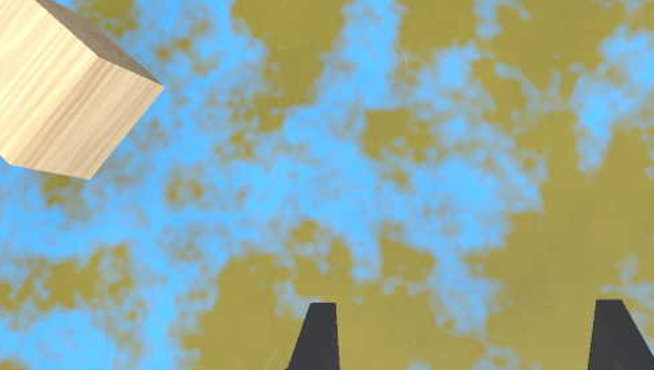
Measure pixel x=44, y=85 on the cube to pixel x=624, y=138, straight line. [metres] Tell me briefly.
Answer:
Just about 0.185 m.
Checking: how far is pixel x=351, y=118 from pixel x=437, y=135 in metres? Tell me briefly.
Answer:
Roughly 0.031 m in a straight line.
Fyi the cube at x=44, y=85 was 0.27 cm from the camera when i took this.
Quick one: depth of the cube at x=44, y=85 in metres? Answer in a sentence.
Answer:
0.27 cm can't be right. It looks like about 0.268 m.
